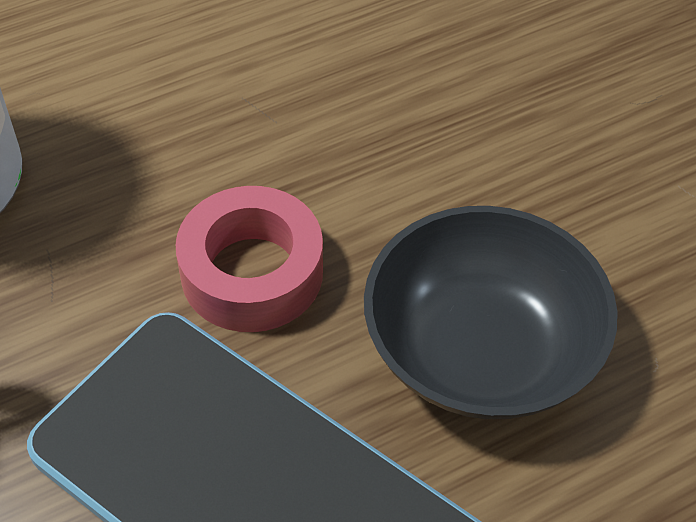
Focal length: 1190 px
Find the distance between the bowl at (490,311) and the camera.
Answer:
431 millimeters.
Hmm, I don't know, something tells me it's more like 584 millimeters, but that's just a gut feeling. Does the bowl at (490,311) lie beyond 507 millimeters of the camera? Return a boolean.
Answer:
False
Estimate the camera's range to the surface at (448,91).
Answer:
502 millimeters.
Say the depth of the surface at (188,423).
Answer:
399 millimeters.
